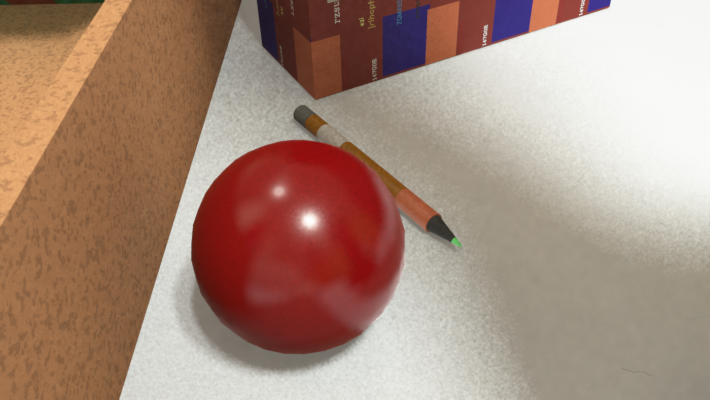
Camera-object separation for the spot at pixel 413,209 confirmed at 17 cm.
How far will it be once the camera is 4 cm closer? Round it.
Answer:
Going by the figure you gave, it's 13 cm.
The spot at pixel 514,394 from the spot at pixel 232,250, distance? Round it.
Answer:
I get 6 cm.
